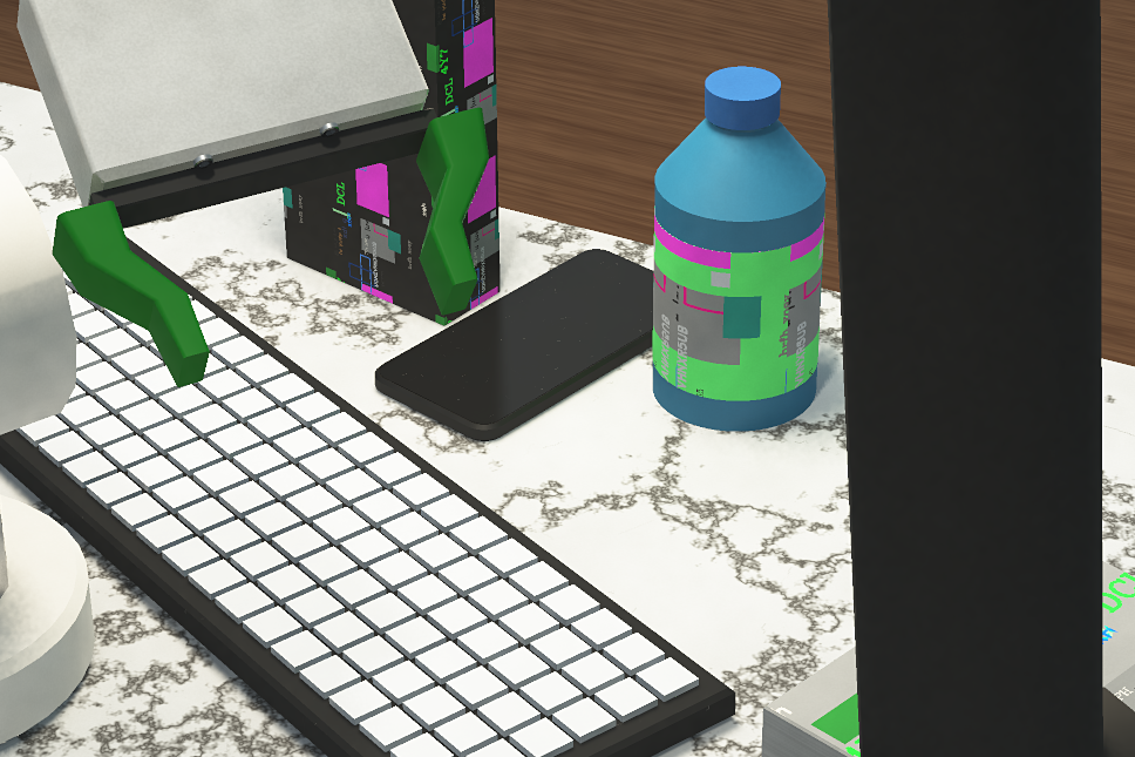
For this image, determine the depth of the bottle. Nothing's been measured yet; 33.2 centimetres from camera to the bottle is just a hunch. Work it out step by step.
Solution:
True size ≈ 15.1 cm
Edges: (736, 431), (741, 67)
Apparent size = √((741 − 736)² + (431 − 67)²) = 364 px
Focal length ≈ 3100 px
Distance = focal length × true size ÷ apparent size = 3100 × 15.1 ÷ 364 = 128.6 cm
